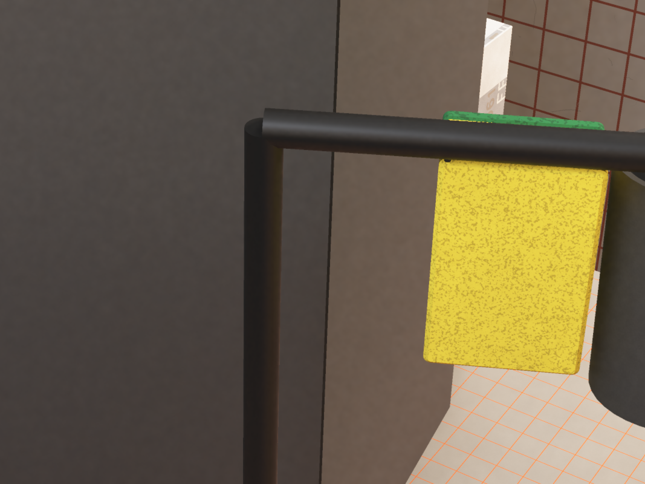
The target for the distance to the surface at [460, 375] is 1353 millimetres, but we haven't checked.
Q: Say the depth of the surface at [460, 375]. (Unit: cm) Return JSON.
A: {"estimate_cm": 121.6}
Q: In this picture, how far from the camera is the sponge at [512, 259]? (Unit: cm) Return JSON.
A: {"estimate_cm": 64.4}
